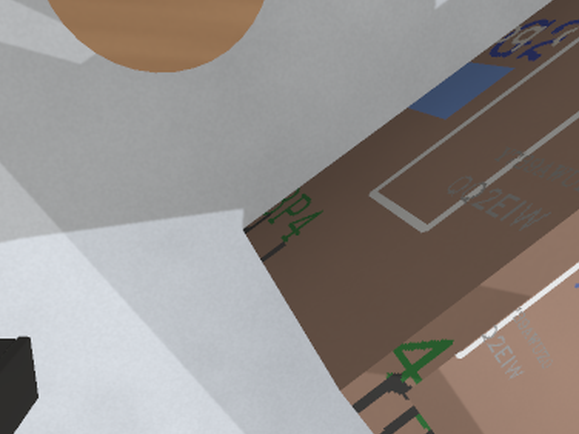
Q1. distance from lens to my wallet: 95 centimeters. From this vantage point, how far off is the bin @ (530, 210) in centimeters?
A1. 8.3 centimeters.

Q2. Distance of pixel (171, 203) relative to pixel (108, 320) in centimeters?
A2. 2.7 centimeters.

